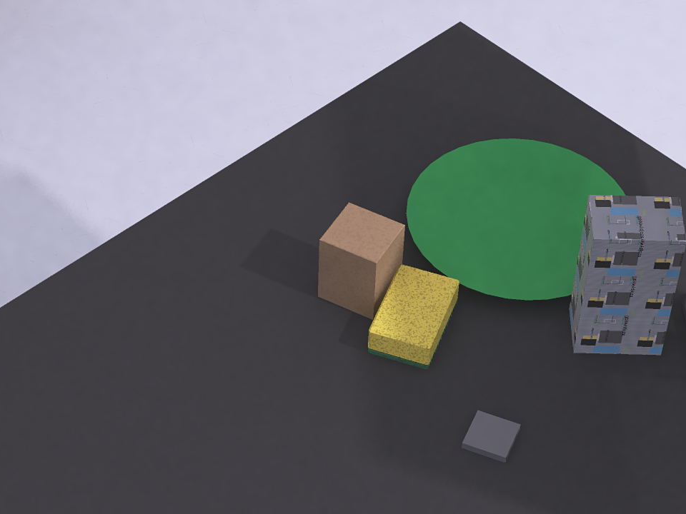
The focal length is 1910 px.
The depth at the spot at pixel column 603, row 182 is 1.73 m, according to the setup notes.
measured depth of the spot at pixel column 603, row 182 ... 1.73 m.
